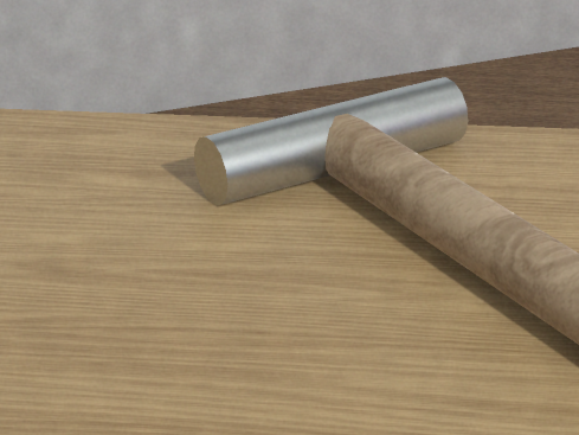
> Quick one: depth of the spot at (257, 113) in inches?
118.9
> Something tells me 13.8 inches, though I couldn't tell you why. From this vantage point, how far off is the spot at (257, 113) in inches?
118.9
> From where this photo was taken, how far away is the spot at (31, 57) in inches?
114.5
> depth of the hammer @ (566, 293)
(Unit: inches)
22.3
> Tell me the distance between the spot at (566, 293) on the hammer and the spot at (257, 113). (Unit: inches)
97.1
